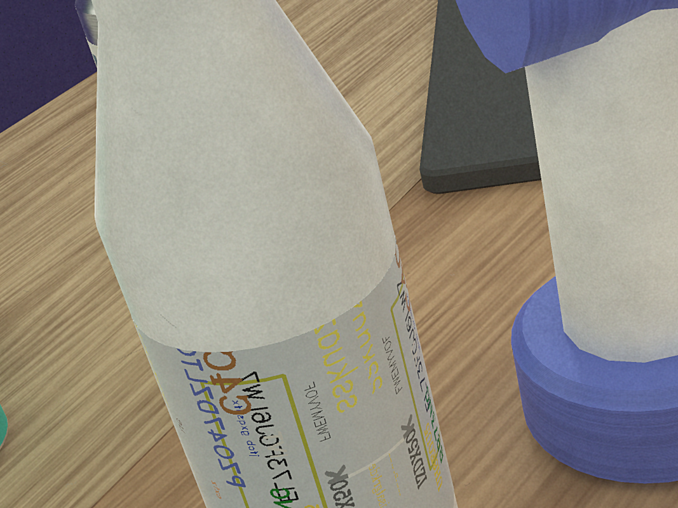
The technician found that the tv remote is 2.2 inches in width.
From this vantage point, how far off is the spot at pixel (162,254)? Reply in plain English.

The spot at pixel (162,254) sits 8.5 inches from the camera.

